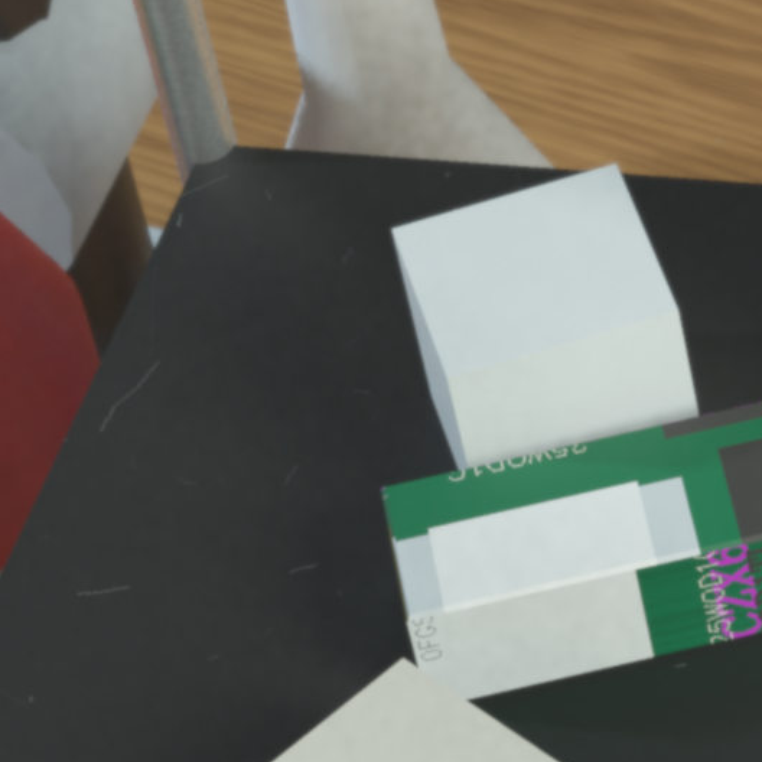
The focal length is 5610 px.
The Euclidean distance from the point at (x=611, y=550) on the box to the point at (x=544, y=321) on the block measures 4.5 cm.
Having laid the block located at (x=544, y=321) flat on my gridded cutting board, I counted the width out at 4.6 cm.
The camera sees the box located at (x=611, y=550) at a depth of 97.4 cm.
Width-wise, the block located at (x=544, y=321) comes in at 4.6 cm.
